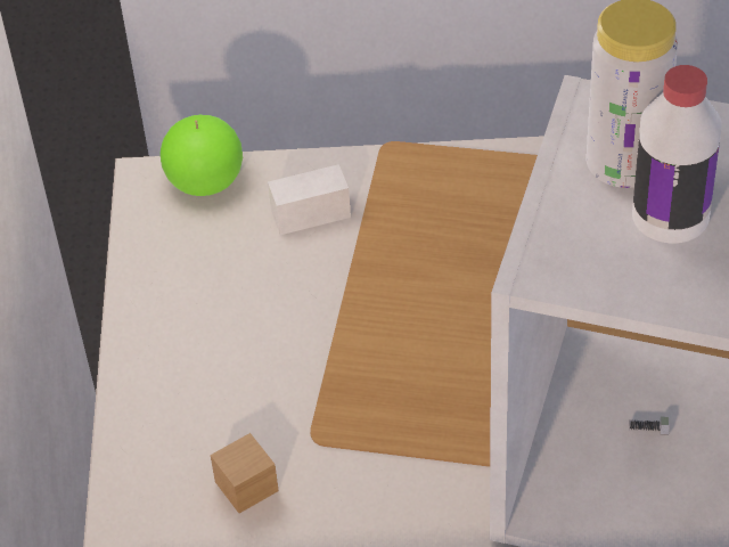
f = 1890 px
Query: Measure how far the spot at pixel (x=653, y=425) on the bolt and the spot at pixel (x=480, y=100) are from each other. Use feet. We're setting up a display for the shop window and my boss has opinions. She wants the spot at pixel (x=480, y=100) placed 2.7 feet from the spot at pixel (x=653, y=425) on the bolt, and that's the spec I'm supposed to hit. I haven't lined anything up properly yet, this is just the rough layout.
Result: 2.3
